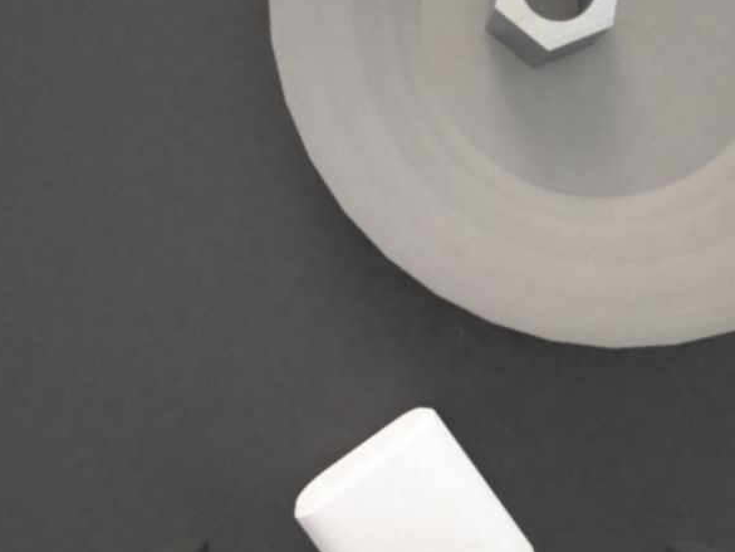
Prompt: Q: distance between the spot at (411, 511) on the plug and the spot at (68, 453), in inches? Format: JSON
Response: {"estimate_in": 3.4}

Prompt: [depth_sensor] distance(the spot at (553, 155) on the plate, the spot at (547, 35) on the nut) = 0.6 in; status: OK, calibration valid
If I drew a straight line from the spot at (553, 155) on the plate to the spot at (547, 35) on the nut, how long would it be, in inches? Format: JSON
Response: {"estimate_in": 0.6}

